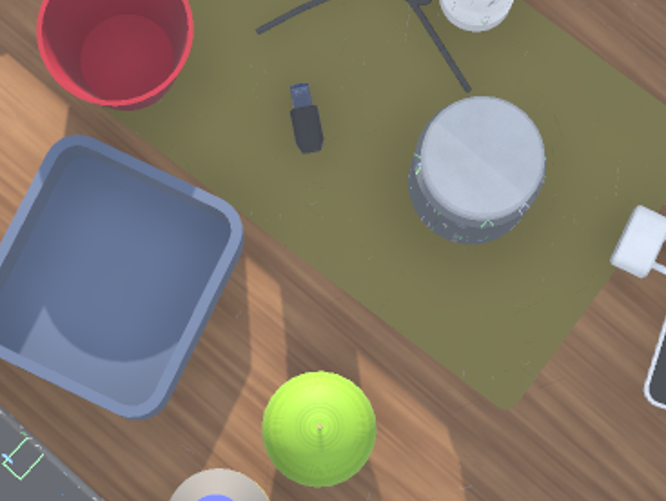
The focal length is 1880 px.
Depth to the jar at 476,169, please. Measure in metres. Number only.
1.079
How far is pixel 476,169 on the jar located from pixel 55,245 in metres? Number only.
0.27
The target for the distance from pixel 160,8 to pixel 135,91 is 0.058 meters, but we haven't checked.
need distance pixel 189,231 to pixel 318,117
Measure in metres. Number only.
0.106
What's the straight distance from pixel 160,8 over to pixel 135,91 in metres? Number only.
0.057
